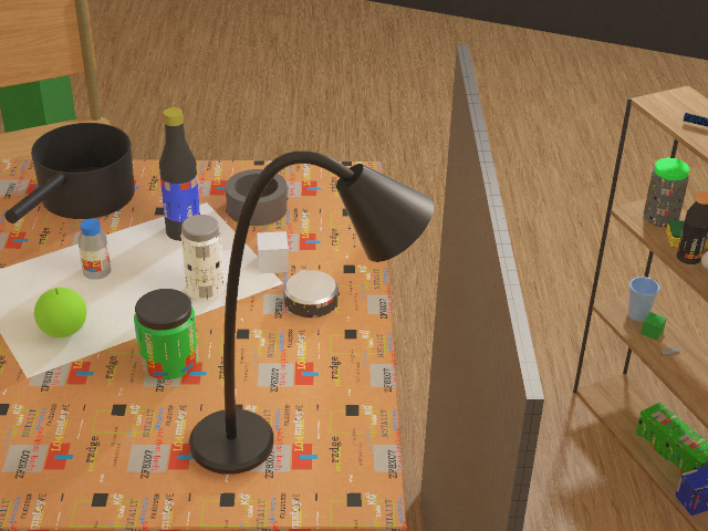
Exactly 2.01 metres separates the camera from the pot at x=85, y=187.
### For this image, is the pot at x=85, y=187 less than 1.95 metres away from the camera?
no

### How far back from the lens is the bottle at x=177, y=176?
1.92 metres from the camera.

